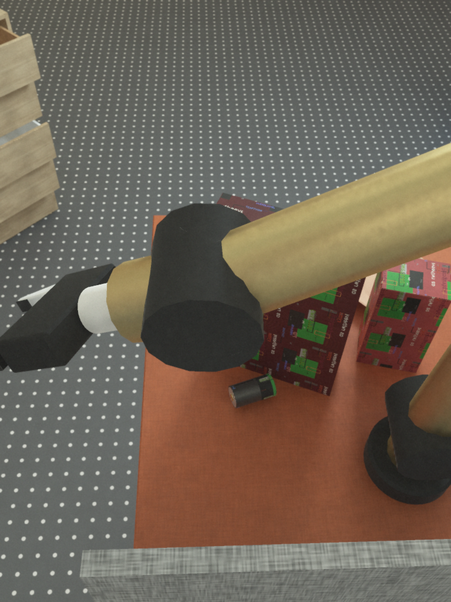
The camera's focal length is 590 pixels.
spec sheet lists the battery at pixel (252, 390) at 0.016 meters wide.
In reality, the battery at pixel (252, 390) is 0.016 meters wide.
